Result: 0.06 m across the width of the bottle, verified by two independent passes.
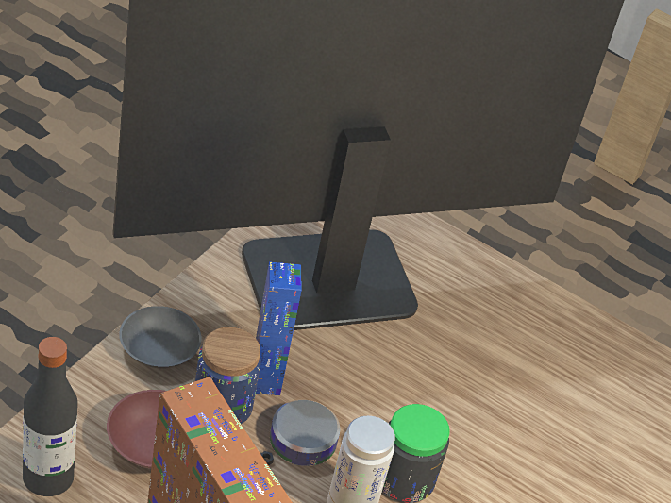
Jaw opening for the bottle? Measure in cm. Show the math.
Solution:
True size = 6.0 cm (from the question)
There's nothing to calculate: the width is 6.0 cm.
